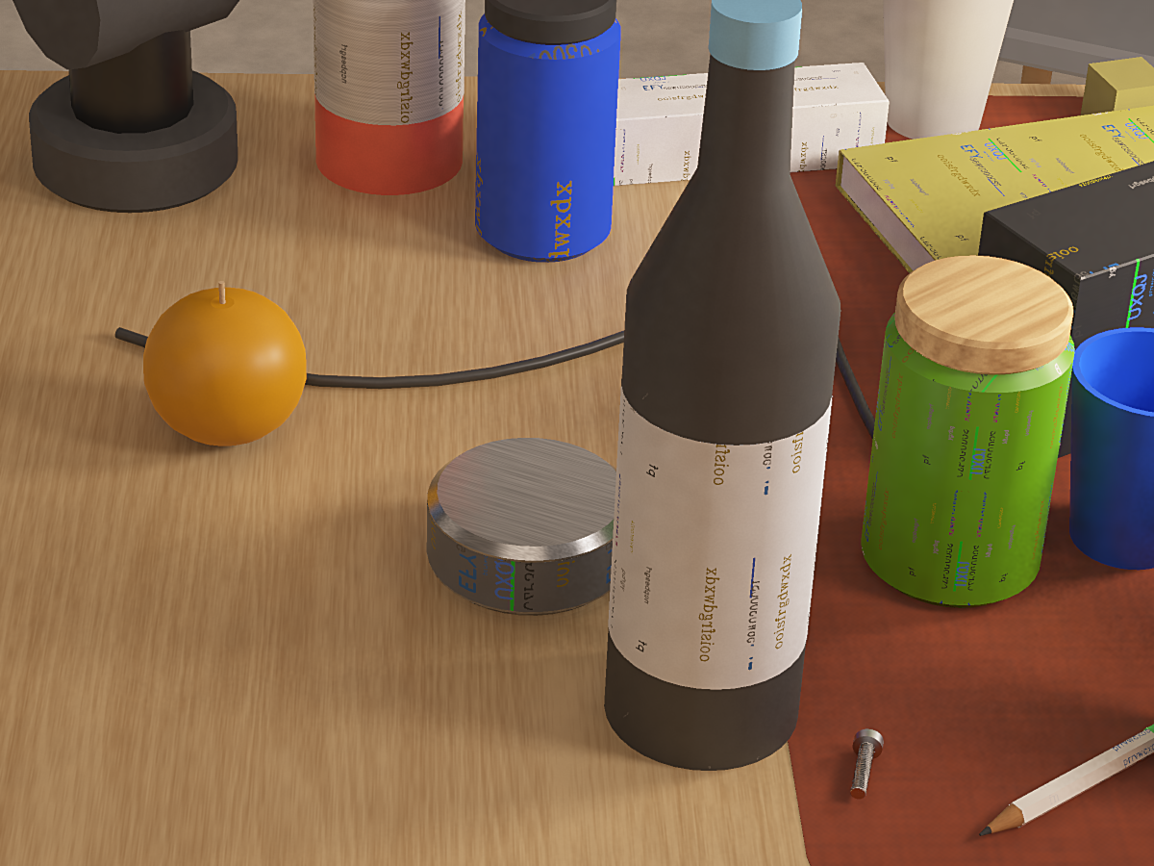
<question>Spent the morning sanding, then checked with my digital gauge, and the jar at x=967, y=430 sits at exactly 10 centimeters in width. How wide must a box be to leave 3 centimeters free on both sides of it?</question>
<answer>It works out to 16 centimeters.</answer>
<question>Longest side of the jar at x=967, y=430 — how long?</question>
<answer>19.4 centimeters end to end.</answer>
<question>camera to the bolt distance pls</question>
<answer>Depth: 143.4 centimeters.</answer>
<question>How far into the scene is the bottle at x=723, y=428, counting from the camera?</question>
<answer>The depth is 131.6 centimeters.</answer>
